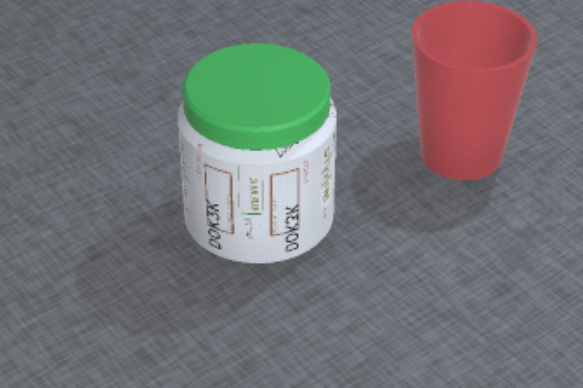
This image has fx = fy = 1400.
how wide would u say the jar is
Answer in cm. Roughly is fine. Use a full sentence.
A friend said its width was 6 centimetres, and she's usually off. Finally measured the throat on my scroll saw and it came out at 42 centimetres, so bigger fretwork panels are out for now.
Measured across, the jar comes to 8 centimetres.
